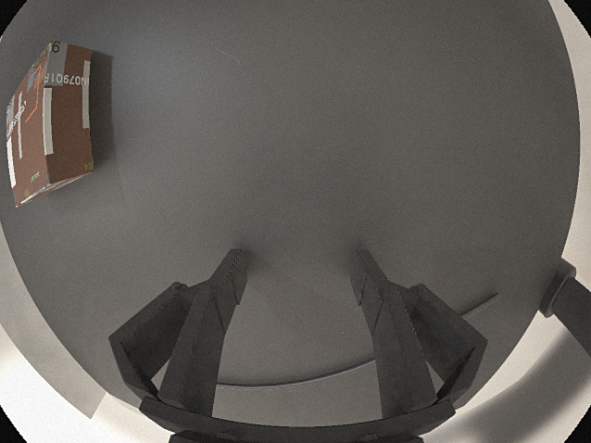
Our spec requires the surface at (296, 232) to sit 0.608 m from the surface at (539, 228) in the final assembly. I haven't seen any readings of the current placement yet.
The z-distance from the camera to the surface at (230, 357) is 0.167 m.
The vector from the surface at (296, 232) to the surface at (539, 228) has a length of 0.235 m.
